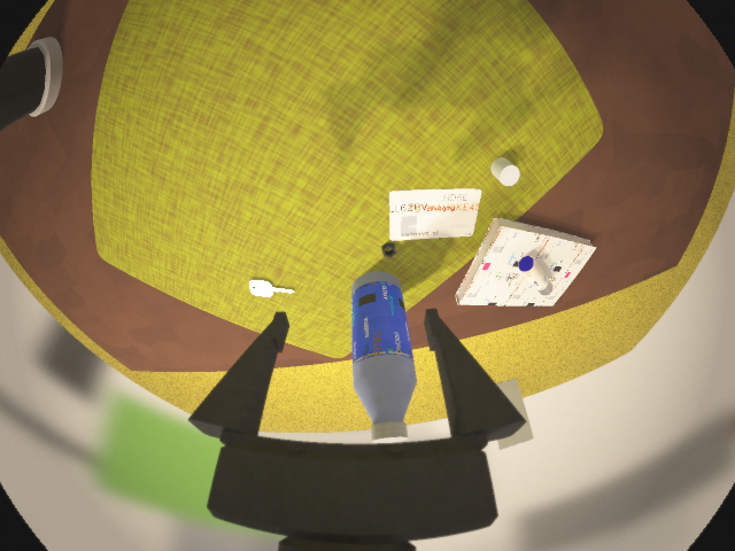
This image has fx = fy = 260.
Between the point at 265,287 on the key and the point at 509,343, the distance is 233.6 centimeters.
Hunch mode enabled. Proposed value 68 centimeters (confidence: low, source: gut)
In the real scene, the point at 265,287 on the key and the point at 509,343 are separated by 233.6 centimeters, point to point.
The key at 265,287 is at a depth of 28.8 centimeters.
